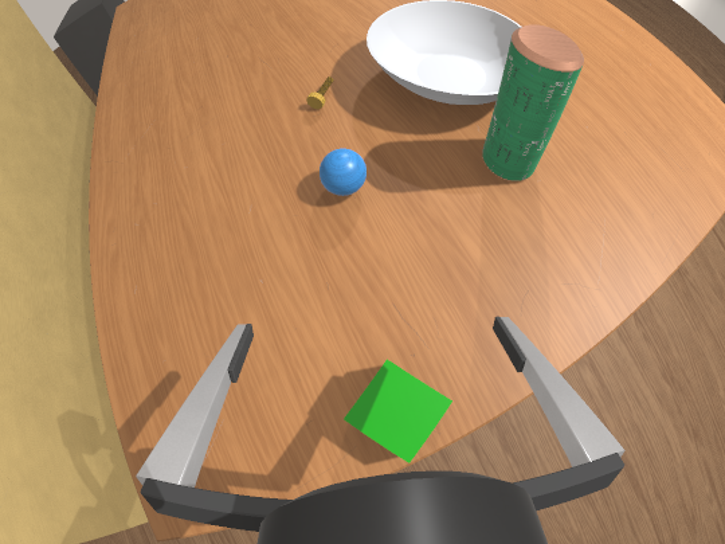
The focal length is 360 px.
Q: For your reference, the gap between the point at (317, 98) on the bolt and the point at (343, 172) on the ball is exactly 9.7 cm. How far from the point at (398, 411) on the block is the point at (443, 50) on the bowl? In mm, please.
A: 320
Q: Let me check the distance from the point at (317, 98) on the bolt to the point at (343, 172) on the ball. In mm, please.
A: 97
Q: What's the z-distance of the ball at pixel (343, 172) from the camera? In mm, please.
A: 223
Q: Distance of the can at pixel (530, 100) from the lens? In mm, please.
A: 169
